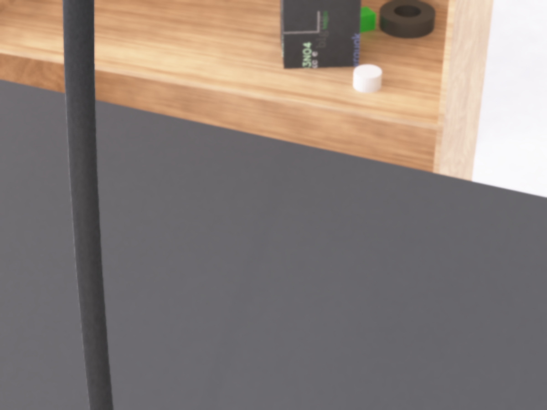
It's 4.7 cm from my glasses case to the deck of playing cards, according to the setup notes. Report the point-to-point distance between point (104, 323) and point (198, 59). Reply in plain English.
Between point (104, 323) and point (198, 59), the distance is 88.1 cm.
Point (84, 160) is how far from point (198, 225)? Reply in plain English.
A string stretched from point (198, 225) to point (84, 160) would measure 40.5 cm.
